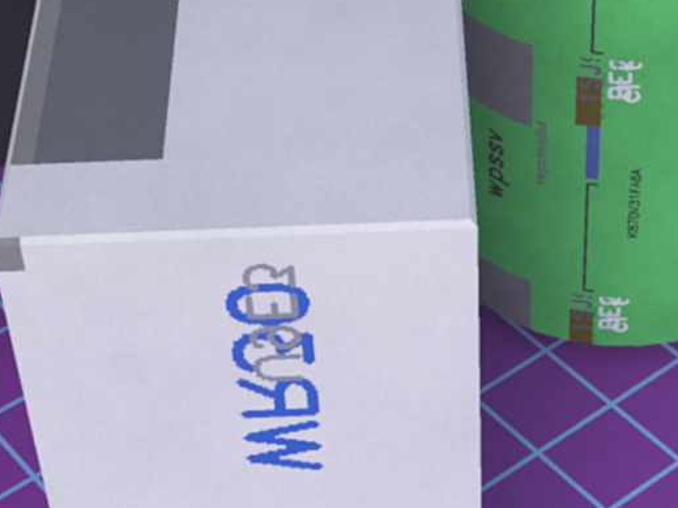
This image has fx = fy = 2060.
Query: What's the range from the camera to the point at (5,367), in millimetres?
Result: 468
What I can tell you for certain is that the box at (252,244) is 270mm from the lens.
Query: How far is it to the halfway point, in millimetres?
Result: 135
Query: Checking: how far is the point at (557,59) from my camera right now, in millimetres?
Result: 407
